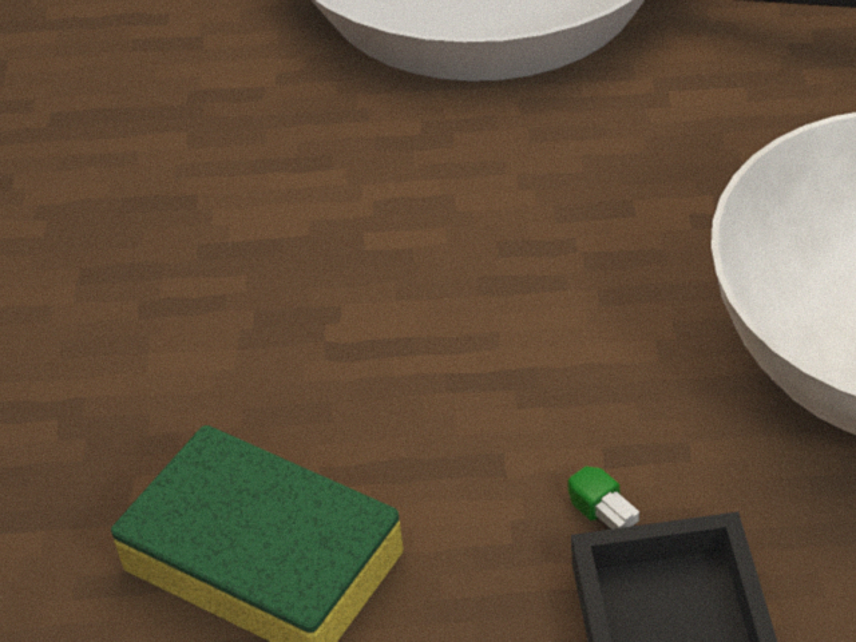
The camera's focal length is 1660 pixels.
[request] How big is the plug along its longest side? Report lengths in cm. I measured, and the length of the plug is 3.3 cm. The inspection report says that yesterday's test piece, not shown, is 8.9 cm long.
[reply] 3.3 cm
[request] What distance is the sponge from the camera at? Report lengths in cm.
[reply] 67 cm
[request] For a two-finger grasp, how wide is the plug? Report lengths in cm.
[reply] 2 cm
